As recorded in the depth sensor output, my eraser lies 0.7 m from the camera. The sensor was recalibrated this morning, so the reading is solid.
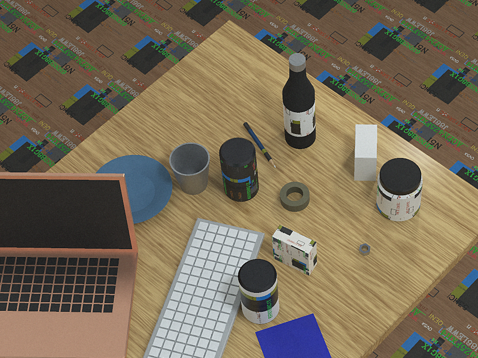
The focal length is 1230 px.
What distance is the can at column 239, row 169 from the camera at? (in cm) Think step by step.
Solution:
True size ≈ 6.4 cm
Edges: (221, 171), (257, 167)
Size in pixels = √((257 − 221)² + (171 − 167)²) = 36 px
Depth = focal length × true size ÷ size in pixels = 1230 × 6.4 ÷ 36 = 218.7 cm
